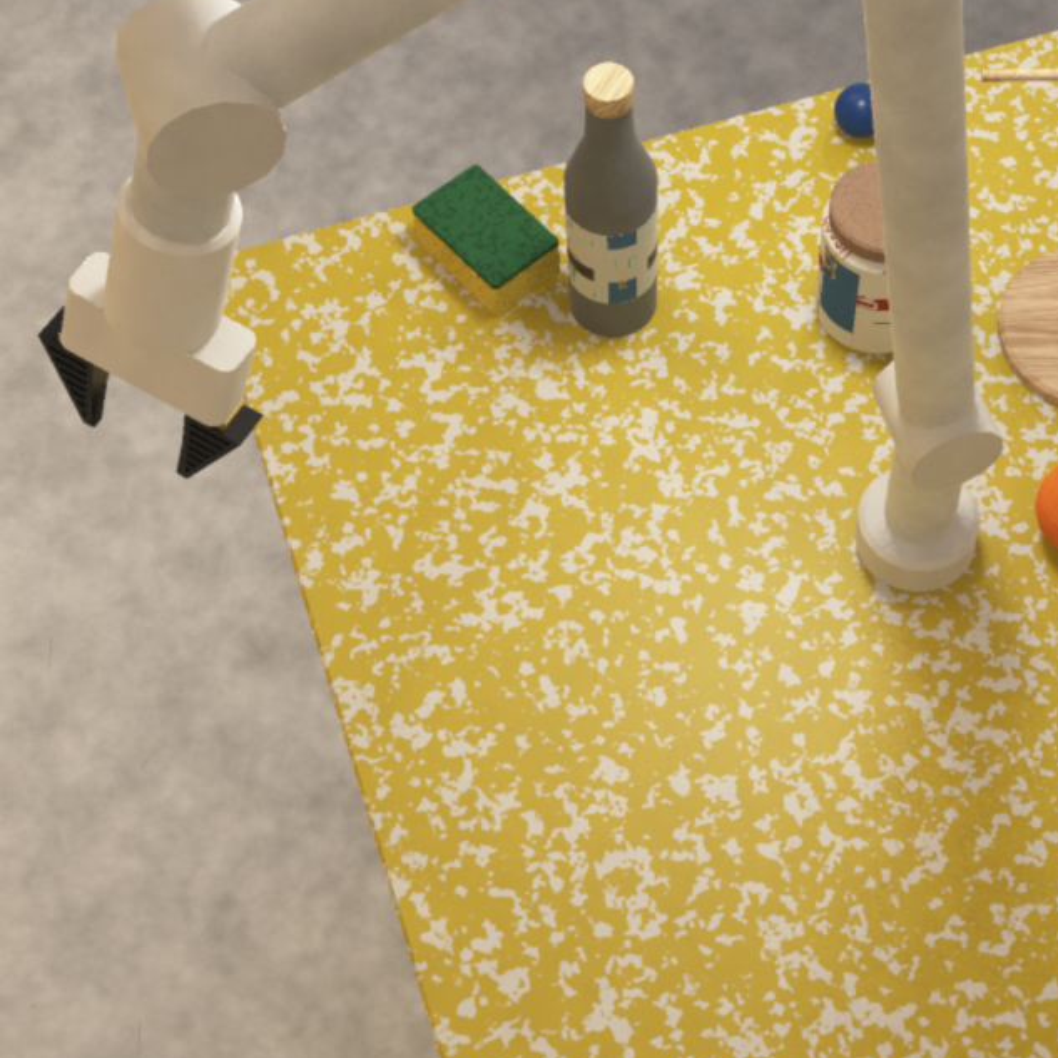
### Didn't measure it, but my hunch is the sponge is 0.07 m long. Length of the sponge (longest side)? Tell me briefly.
I'd say 0.1 m.

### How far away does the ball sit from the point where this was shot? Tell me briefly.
Depth: 1.72 m.

